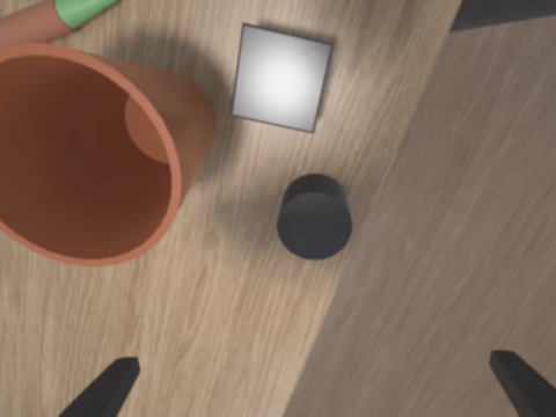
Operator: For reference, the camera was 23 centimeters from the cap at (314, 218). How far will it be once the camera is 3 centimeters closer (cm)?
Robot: 20 centimeters
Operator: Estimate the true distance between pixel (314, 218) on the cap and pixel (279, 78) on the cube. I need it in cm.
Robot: 9 centimeters
